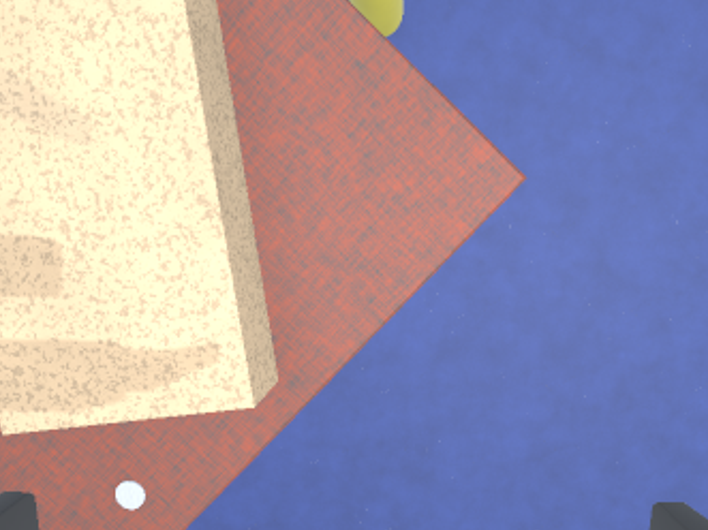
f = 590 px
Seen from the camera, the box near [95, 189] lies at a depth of 349 mm.
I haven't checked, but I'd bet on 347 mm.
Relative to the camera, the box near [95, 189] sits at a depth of 349 mm.
